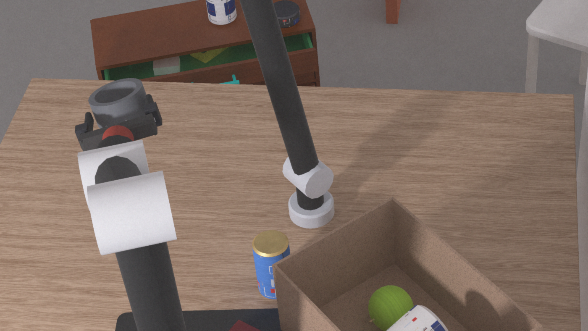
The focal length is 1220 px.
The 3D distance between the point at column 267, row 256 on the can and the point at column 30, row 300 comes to 1.5 feet.
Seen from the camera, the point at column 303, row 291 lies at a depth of 7 feet.
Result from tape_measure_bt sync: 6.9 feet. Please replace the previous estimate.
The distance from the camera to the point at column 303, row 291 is 6.9 feet.
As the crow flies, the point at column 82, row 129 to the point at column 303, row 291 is 1.5 feet.
